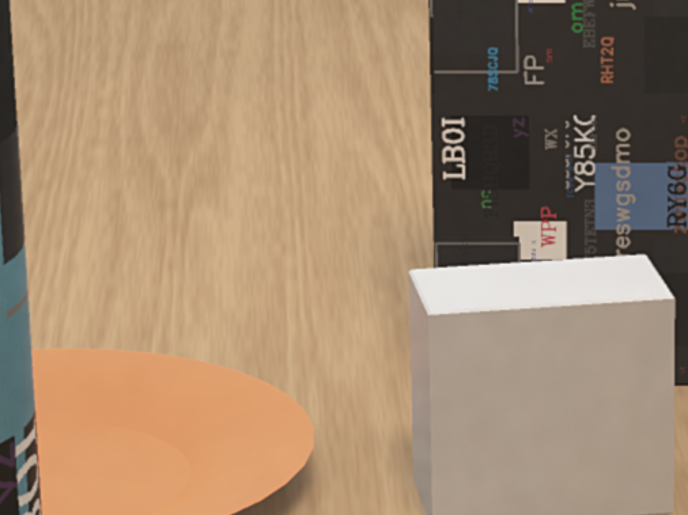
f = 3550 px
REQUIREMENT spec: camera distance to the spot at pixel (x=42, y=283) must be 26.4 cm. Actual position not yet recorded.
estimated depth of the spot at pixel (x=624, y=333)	97.9 cm.
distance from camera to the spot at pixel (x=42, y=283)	121 cm.
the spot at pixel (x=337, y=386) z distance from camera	110.6 cm.
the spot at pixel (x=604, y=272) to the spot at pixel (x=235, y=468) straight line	11.9 cm.
